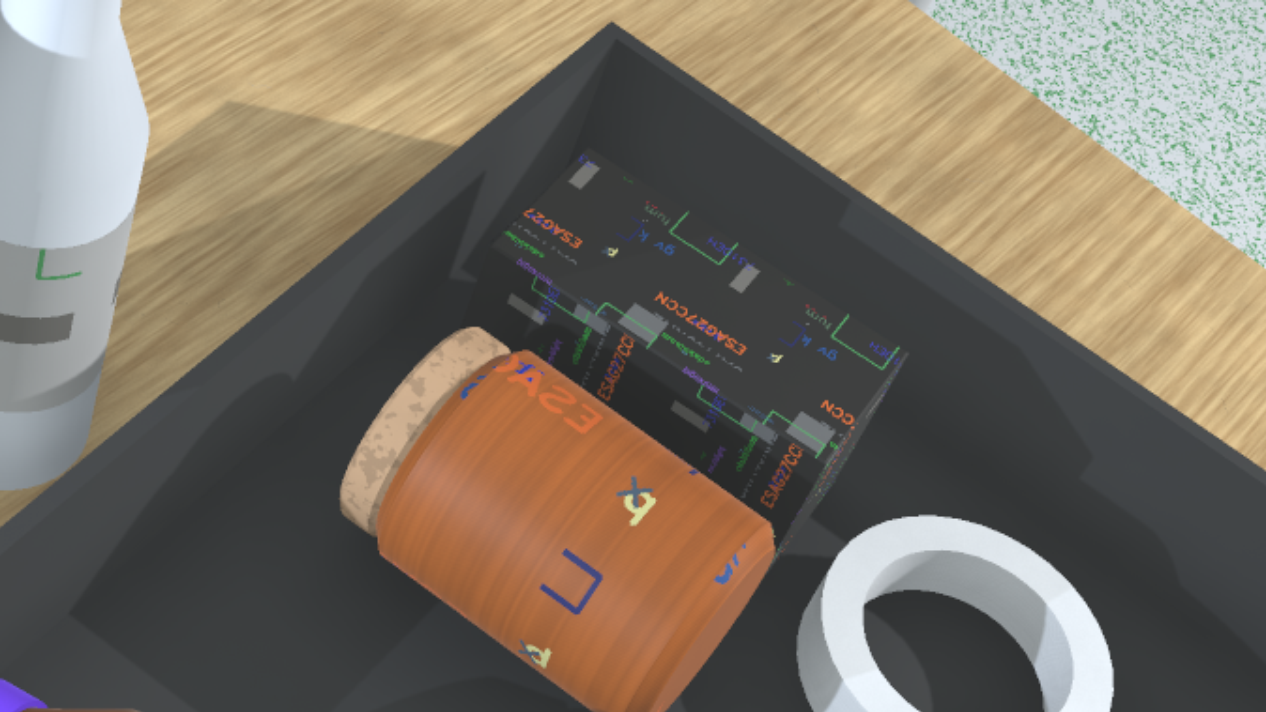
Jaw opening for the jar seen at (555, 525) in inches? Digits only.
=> 3.2
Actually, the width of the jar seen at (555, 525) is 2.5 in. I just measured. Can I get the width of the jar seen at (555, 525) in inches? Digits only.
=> 2.5
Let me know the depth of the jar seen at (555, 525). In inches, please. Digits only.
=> 24
